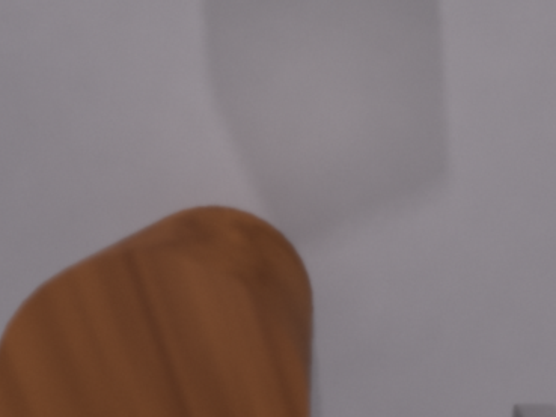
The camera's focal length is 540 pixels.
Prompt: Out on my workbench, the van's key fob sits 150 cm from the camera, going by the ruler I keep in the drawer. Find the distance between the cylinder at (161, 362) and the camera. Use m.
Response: about 0.064 meters

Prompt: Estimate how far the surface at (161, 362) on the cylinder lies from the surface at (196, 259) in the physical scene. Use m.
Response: about 0.013 meters

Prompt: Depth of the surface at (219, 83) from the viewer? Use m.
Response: about 0.101 meters

